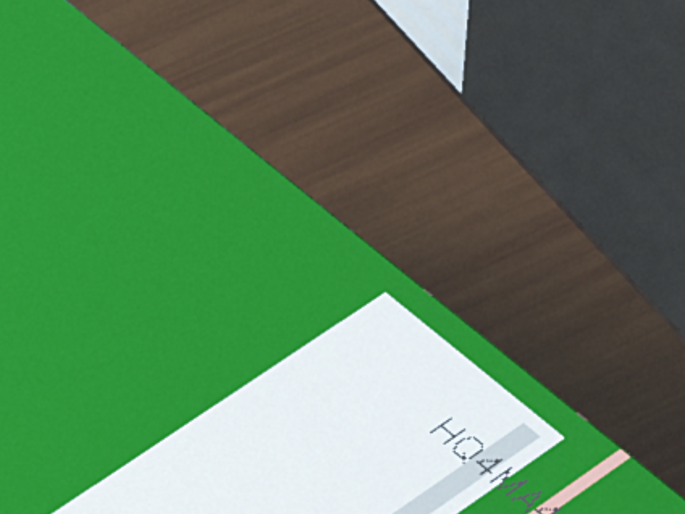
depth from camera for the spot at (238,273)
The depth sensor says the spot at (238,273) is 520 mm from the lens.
520 mm.
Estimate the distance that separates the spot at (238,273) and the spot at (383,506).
Roughly 34 mm.
